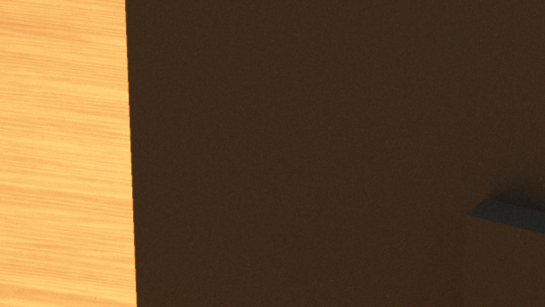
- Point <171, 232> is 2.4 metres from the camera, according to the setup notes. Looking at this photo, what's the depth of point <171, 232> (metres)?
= 2.4
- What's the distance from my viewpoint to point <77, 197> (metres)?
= 3.01
